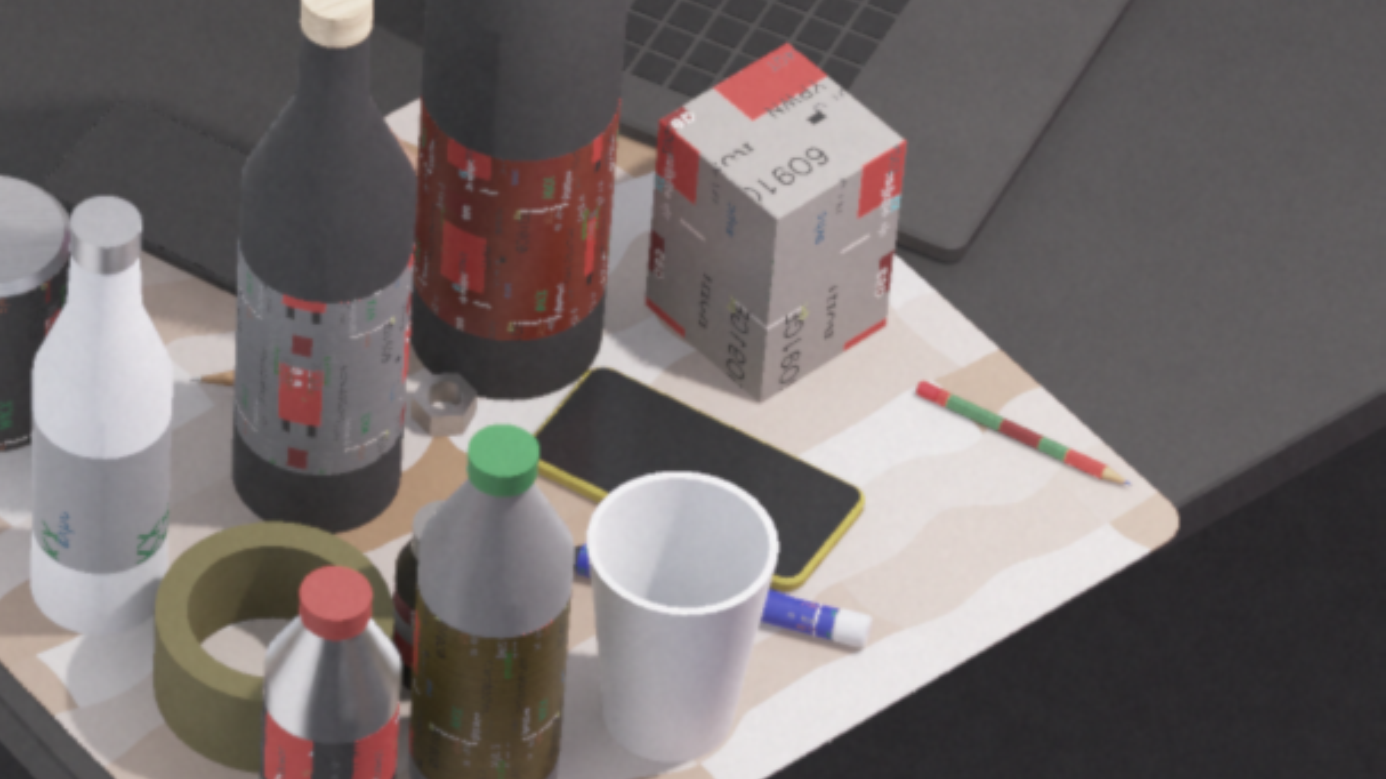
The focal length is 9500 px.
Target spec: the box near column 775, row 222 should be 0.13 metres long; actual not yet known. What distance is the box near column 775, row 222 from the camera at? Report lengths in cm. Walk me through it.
Real size ≈ 15.9 cm
Endpoints: (755, 398), (791, 45)
Size in the image = √((791 - 755)² + (398 - 45)²) = 355 px
Depth = focal length × real size / size in the image = 9500 × 15.9 / 355 = 425.5 cm
